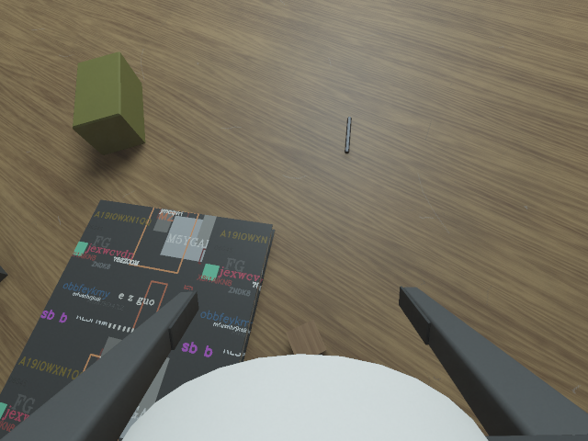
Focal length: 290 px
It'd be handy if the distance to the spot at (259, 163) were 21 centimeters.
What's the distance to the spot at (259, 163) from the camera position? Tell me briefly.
It's 25.5 centimeters away.

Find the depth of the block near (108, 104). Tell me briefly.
It's roughly 24.9 centimeters from the lens.

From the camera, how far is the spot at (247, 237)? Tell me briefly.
Around 21.5 centimeters.

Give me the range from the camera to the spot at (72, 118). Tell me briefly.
That's 30.4 centimeters.

